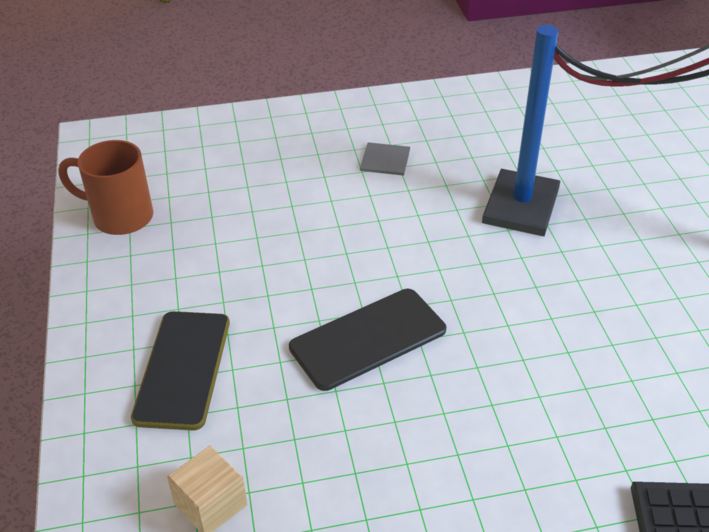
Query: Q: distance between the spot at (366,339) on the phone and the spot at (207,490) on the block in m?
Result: 0.242
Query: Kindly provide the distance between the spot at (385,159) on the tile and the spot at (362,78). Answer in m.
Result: 1.327
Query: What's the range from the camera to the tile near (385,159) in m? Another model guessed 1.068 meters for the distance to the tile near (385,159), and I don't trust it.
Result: 1.145
